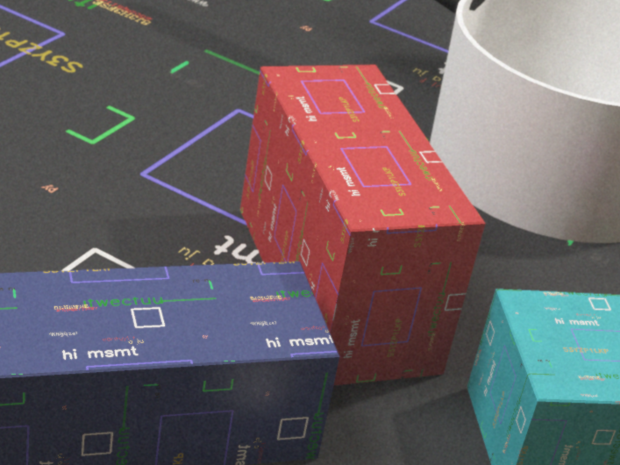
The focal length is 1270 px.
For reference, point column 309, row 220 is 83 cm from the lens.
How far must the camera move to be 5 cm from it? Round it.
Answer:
78 cm
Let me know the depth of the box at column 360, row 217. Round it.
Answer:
77 cm
